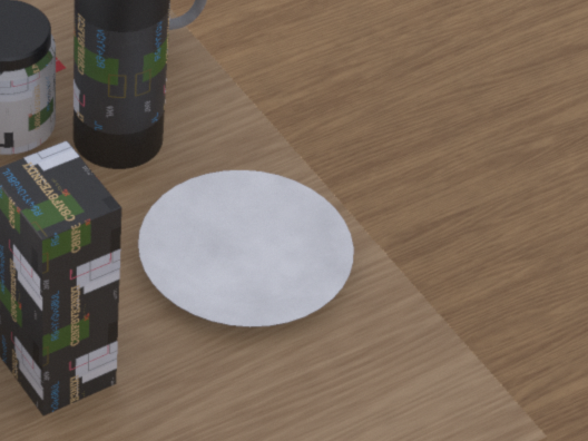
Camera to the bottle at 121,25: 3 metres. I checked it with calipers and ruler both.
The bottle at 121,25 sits 3 metres from the camera.
